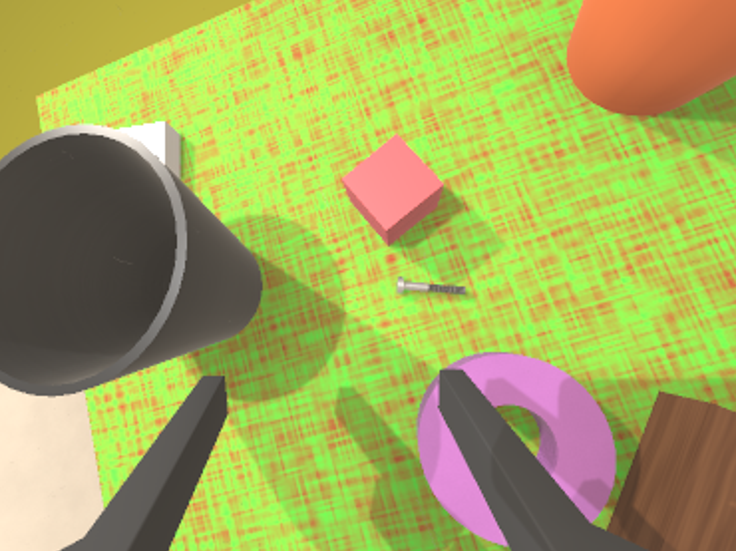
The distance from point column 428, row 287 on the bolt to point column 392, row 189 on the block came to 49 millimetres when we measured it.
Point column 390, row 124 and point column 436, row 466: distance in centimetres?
I get 16.3 cm.
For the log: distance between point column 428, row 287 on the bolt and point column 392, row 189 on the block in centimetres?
You said it's 4.9 cm.
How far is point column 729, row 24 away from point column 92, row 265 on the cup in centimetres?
It comes to 24 cm.
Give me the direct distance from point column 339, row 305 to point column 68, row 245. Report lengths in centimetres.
11.9 cm
